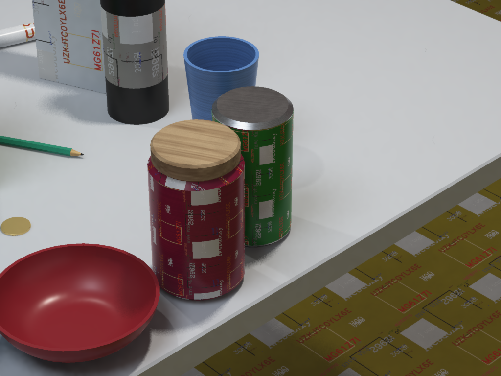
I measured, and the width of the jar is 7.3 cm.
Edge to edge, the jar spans 7.3 cm.
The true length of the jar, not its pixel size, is 14.2 cm.
